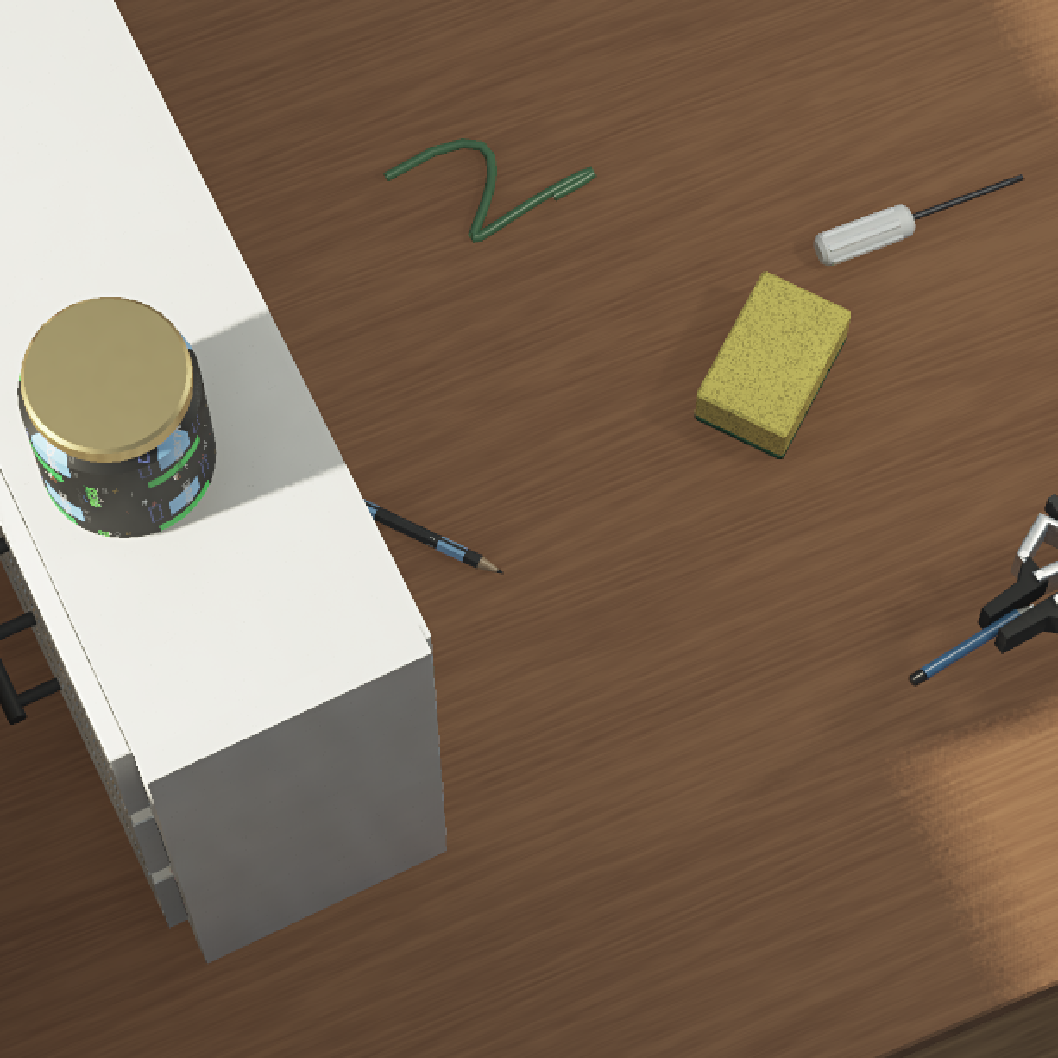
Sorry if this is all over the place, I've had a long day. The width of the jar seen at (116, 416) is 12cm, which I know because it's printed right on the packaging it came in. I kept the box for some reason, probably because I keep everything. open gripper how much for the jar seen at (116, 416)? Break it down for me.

Actual size = 12.0 cm (as stated)
There's nothing to calculate: the width is 12.0 cm.
